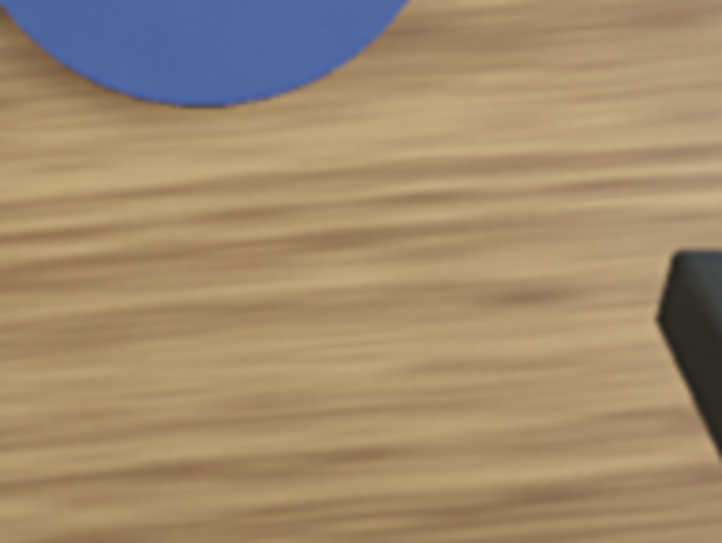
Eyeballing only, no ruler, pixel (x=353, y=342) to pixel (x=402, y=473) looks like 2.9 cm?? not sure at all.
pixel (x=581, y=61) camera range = 23.2 cm.
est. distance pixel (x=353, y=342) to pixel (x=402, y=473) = 2.6 cm.
